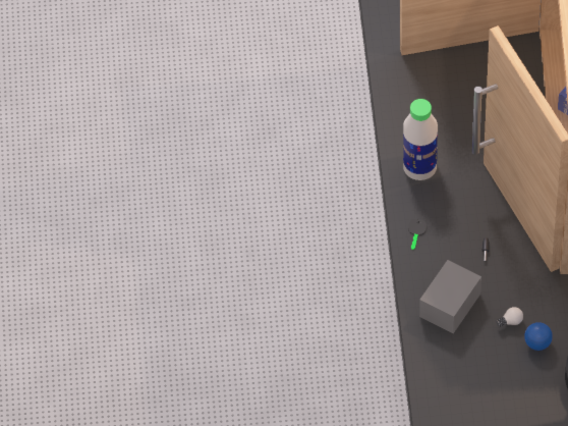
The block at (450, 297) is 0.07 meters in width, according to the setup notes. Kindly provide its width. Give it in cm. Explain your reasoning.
True size = 7.0 cm (given)
There's nothing to calculate: the width is 7.0 cm.
